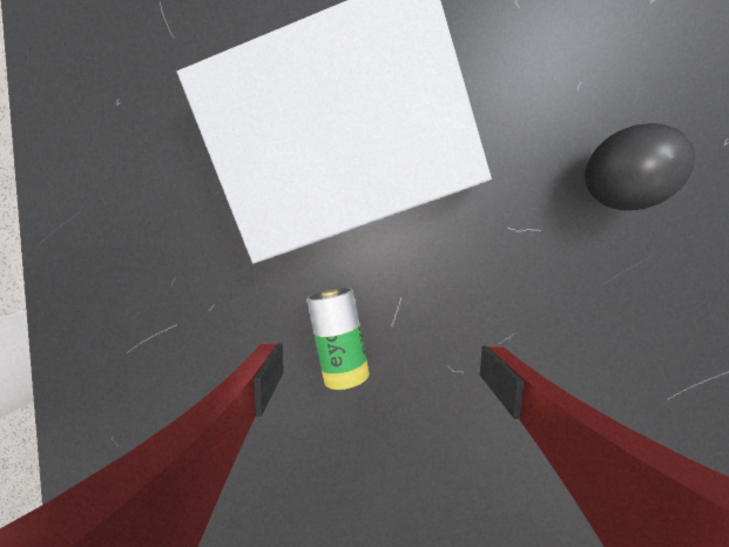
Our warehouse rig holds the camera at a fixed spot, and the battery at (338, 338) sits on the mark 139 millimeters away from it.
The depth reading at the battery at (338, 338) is 139 millimeters.
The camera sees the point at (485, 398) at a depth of 164 millimeters.
